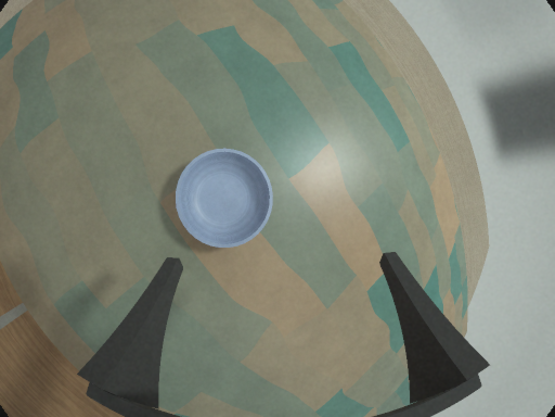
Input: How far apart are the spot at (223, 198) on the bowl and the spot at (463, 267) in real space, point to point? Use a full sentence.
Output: The spot at (223, 198) on the bowl and the spot at (463, 267) are 25.7 inches apart.
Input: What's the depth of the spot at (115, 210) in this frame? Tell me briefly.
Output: The spot at (115, 210) is at a depth of 6 inches.
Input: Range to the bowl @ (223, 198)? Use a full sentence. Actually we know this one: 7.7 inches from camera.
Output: Relative to the camera, the bowl @ (223, 198) sits at a depth of 7.7 inches.
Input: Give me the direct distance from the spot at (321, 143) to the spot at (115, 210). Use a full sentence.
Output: A straight line from the spot at (321, 143) to the spot at (115, 210) would be 9.3 inches long.
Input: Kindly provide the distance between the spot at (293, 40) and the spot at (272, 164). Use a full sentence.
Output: The 3D distance between the spot at (293, 40) and the spot at (272, 164) comes to 7.7 inches.
